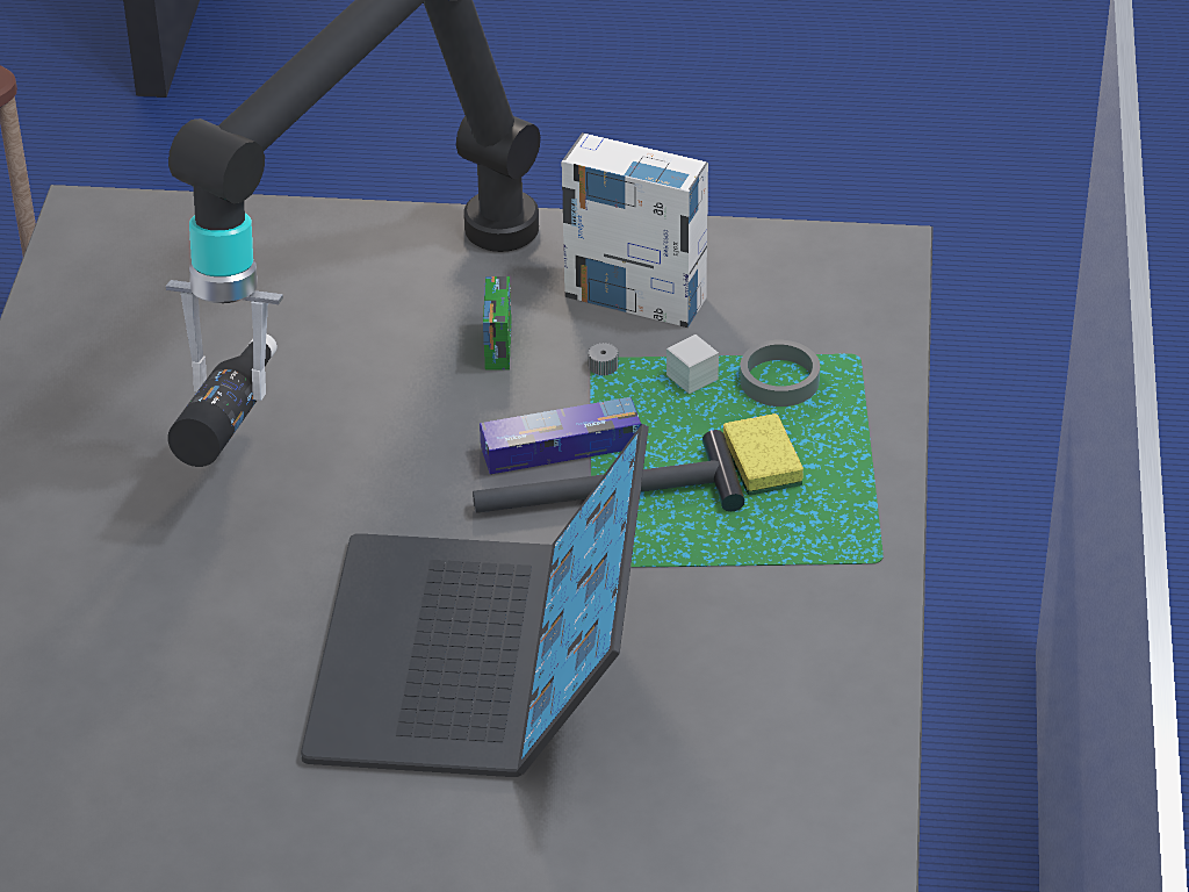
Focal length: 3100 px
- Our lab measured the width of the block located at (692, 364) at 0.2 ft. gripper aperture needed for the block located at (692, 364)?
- 0.2 ft
